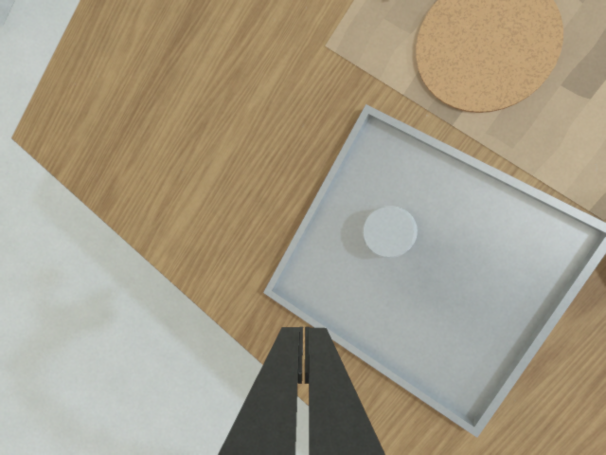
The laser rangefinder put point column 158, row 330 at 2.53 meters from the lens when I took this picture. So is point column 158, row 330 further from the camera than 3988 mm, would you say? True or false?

false

